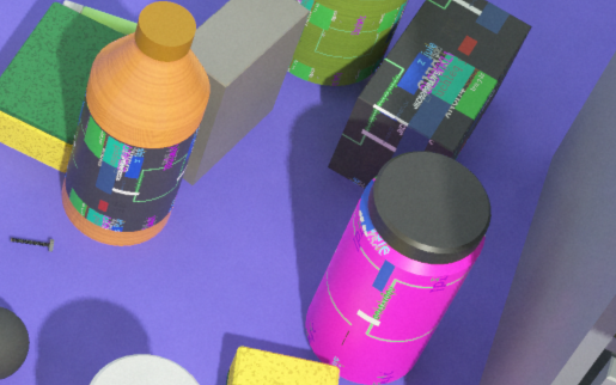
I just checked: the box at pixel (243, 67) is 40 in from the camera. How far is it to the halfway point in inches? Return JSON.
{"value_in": 20}

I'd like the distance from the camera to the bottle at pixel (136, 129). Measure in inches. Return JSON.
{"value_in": 37.7}

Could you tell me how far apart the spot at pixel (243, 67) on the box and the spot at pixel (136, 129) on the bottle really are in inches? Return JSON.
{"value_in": 3.4}

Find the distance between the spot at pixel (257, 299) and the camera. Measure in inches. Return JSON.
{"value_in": 41.3}

